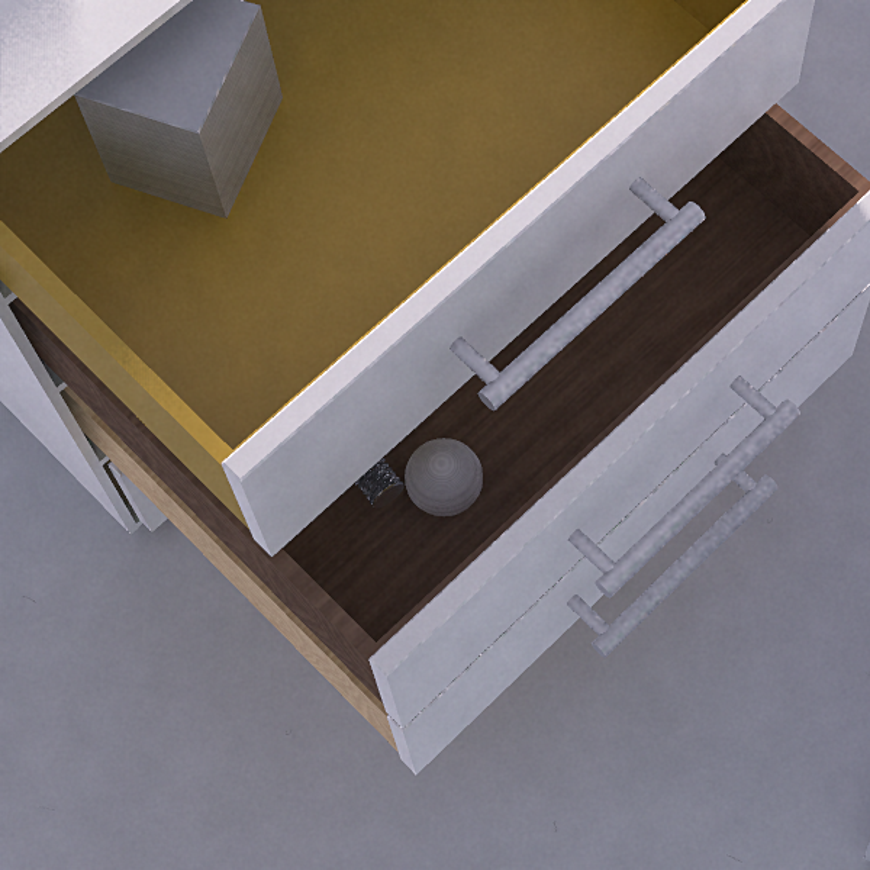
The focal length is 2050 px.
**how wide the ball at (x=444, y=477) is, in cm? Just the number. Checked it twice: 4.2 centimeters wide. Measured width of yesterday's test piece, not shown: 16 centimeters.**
4.2

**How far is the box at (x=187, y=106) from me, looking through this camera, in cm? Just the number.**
100.6

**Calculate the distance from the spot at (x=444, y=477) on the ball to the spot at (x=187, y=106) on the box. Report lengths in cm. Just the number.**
24.4

